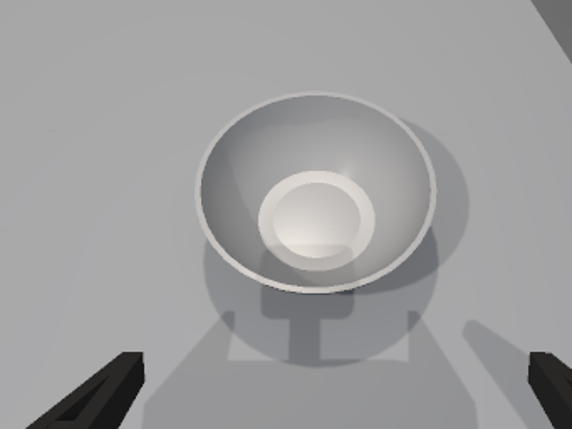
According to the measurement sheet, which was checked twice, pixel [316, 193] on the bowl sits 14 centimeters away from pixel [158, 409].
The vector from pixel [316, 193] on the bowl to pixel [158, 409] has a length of 14 centimeters.
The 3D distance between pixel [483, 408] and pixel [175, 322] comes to 15.8 centimeters.
